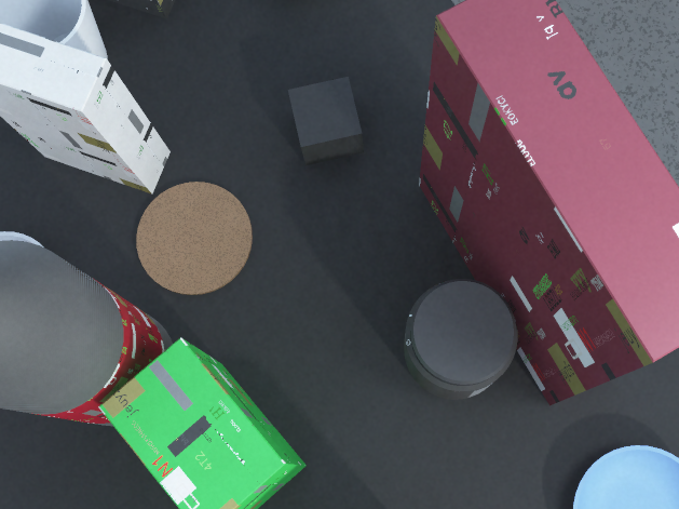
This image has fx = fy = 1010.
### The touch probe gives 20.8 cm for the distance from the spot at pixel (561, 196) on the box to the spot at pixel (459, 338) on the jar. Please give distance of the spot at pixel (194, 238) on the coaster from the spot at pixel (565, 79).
38.2 cm

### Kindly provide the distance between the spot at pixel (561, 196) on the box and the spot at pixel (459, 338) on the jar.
20.8 cm

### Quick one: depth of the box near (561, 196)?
46.8 cm

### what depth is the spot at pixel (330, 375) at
76 cm

